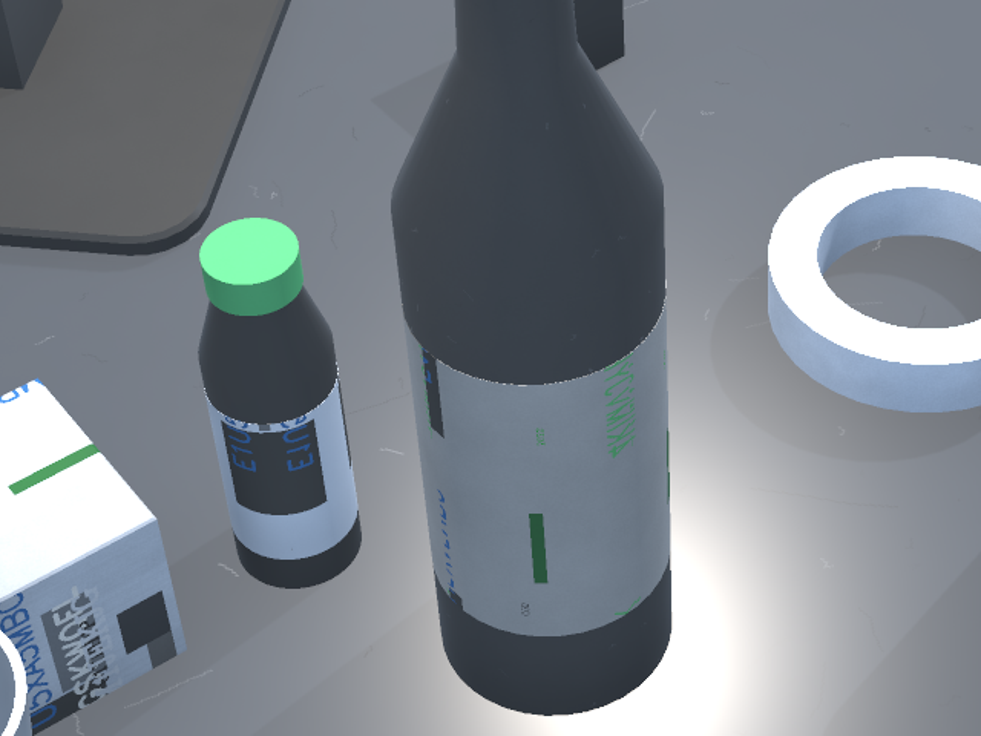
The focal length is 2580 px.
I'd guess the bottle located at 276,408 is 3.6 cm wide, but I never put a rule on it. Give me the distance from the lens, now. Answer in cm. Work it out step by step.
True size ≈ 4.1 cm
Endpoints: (210, 415), (338, 391)
Size in the image = √((338 − 210)² + (415 − 391)²) = 130 px
Depth = focal length × true size / size in the image = 2580 × 4.1 / 130 = 81.4 cm
